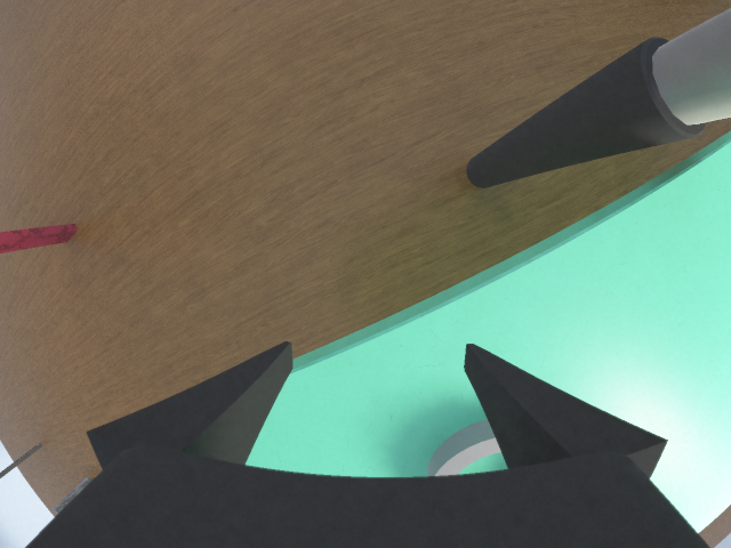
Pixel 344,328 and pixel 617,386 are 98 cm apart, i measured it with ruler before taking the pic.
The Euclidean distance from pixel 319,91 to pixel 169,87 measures 69 cm.
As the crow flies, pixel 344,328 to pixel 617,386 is 98 cm.
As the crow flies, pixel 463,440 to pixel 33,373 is 300 cm.
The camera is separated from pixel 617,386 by 27 cm.
